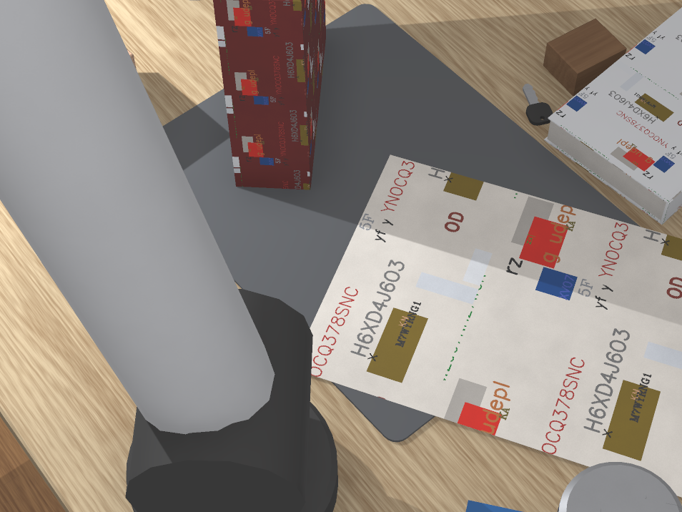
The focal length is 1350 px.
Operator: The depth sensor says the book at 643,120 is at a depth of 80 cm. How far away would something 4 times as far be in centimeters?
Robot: Going by the figure you gave, it's 320 cm.
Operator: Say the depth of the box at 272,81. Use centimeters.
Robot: The camera is 72 cm from the box at 272,81.
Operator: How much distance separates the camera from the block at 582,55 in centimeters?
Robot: 83 cm.
